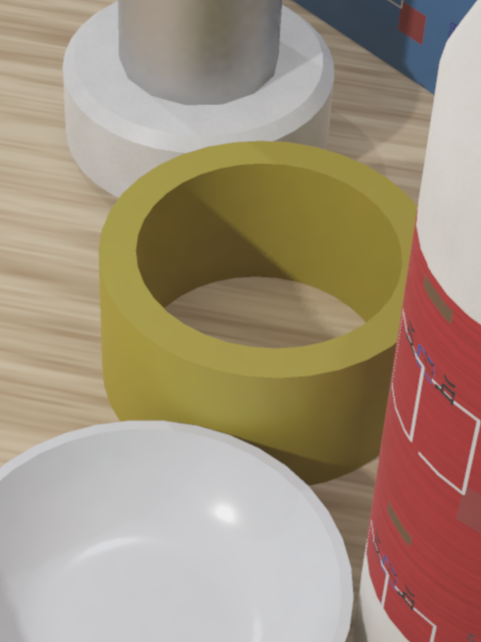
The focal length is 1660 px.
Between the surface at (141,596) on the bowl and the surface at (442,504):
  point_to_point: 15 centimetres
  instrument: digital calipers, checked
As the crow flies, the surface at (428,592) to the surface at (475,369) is 9.6 centimetres.
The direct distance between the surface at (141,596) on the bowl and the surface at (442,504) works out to 15 centimetres.
